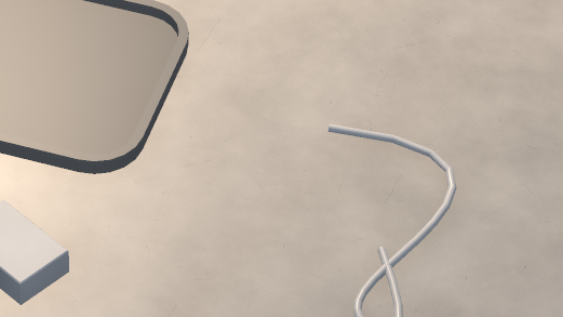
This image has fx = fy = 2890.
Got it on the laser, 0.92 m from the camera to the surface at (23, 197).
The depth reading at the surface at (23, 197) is 0.92 m.
